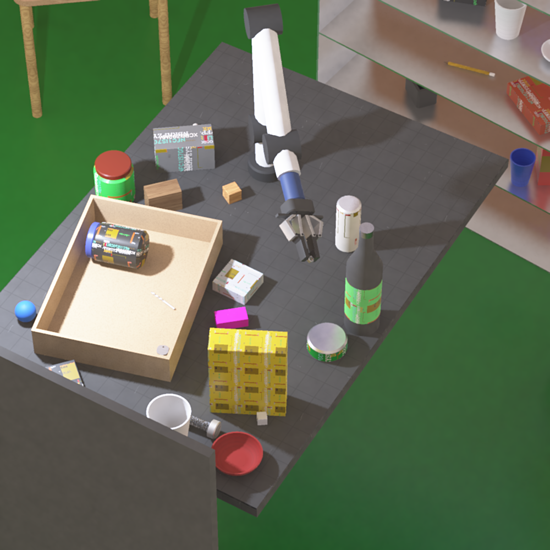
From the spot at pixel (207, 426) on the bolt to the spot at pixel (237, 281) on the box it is 1.3 ft.
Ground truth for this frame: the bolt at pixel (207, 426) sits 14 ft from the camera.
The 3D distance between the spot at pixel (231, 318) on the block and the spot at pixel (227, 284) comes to 0.3 ft.
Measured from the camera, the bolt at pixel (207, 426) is 14 ft away.
